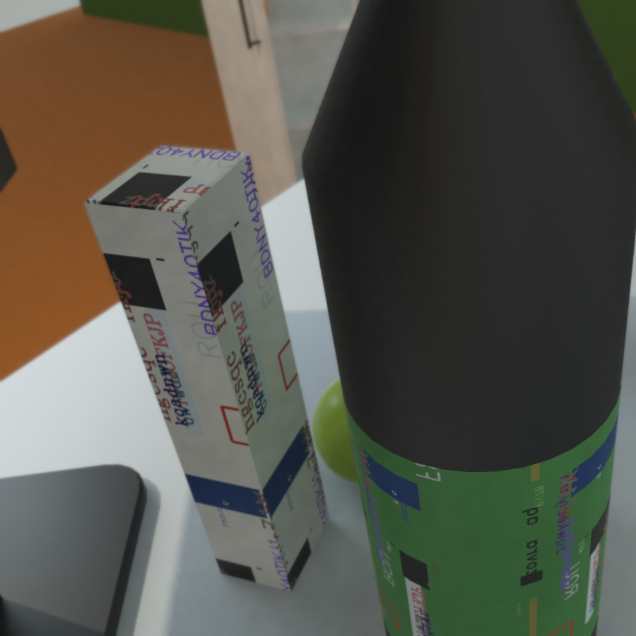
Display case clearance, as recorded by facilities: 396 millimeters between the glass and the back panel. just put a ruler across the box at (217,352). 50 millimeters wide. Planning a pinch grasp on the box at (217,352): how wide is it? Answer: 50 millimeters
